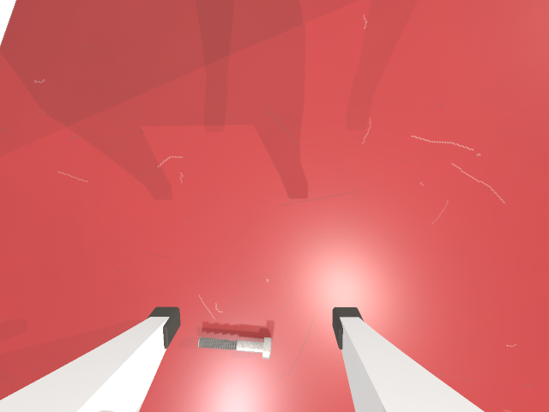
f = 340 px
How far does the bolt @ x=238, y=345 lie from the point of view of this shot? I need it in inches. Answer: 7.5 inches
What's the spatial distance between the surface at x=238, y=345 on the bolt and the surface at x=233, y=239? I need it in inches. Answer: 2.4 inches
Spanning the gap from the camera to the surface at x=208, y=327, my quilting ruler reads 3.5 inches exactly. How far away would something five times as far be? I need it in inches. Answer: 17.5 inches
